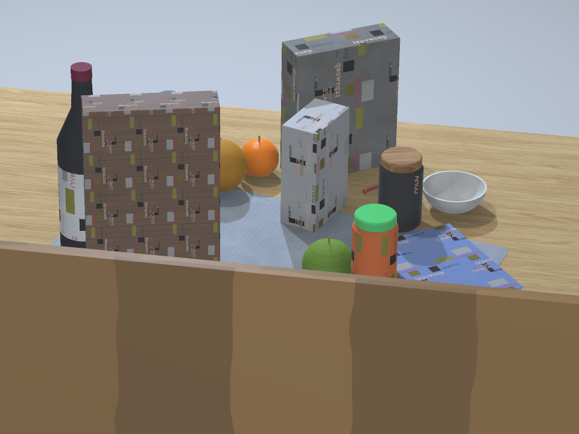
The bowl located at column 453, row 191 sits 3.82 metres from the camera.
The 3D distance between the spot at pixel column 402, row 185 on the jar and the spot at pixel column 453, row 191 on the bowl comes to 0.16 metres.
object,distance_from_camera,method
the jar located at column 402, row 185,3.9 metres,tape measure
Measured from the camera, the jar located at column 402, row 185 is 3.9 metres away.
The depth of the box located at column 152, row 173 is 3.66 metres.
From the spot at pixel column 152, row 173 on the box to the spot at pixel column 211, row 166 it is 0.09 metres.
